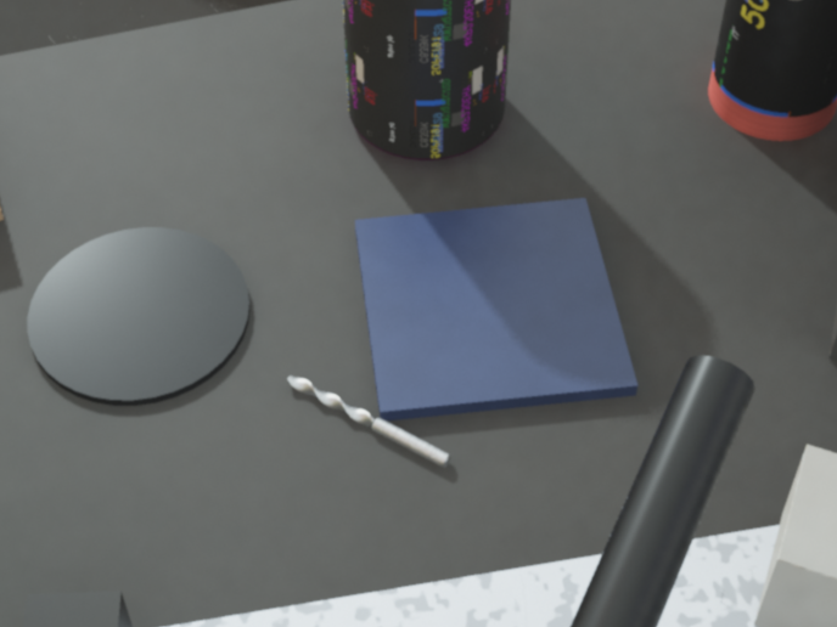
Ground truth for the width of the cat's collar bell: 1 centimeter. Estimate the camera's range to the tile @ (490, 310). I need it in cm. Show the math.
Actual span ≈ 10.2 cm
Edge pixels: (368, 320), (613, 295)
Span in the image = √((613 − 368)² + (320 − 295)²) = 246 px
Focal length ≈ 1460 px
Distance = focal length × actual span / span in the image = 1460 × 10.2 / 246 = 60.5 cm
